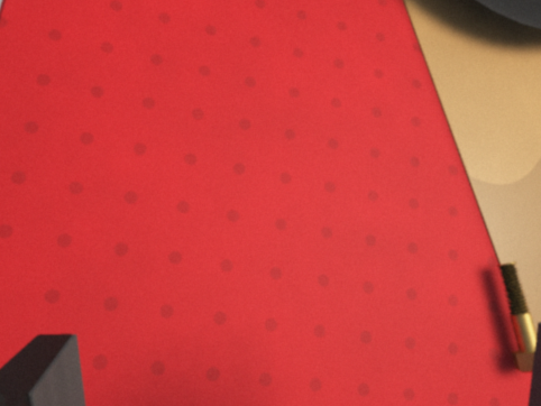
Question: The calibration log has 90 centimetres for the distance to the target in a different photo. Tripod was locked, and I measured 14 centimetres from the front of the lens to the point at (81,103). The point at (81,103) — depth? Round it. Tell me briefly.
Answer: The answer is 14 centimetres.

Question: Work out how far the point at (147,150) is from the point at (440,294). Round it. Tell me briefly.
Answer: It comes to 10 centimetres.

